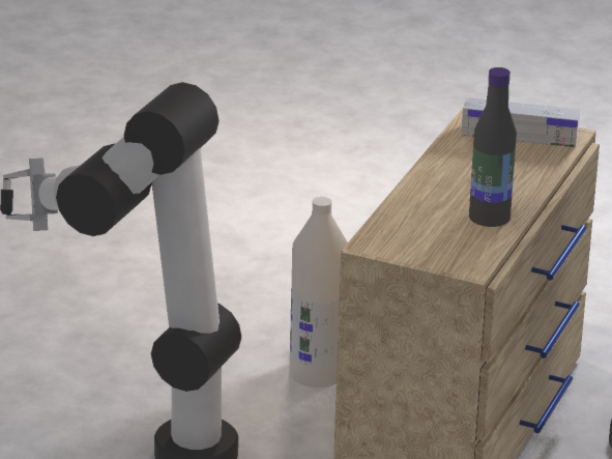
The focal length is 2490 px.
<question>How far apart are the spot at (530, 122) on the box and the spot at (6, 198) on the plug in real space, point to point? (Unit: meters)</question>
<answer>~0.8 m.</answer>
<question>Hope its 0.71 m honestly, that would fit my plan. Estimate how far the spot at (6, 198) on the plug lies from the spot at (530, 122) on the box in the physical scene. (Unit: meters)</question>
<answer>~0.8 m.</answer>
